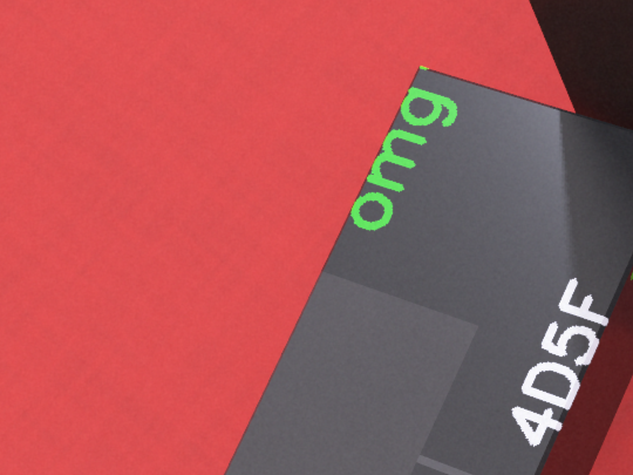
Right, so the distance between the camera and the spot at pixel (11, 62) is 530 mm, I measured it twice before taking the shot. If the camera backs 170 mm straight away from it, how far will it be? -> 700 mm
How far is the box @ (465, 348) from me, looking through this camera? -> 437 mm
